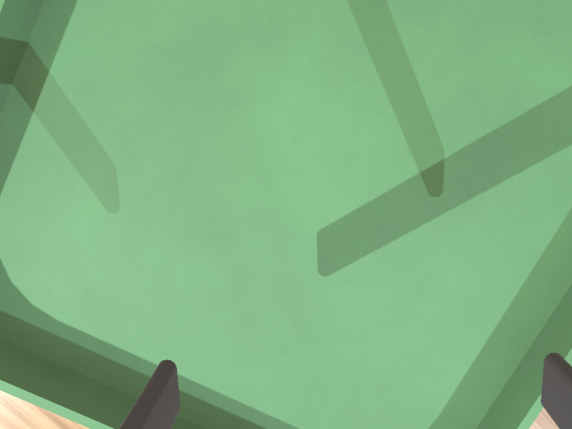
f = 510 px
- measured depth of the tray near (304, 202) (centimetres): 18
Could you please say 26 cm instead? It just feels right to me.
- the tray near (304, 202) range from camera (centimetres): 18
